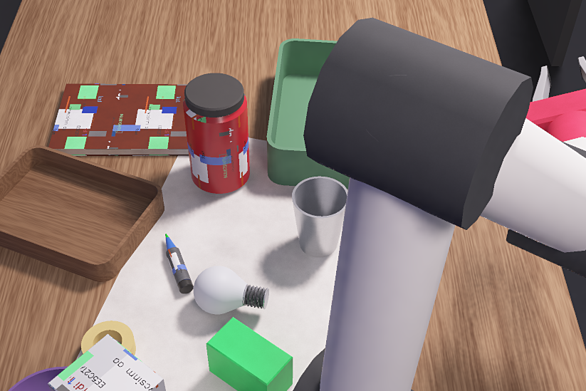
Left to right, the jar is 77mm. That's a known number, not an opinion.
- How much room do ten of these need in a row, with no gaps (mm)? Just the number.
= 770
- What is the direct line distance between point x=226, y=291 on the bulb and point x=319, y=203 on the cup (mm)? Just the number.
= 177
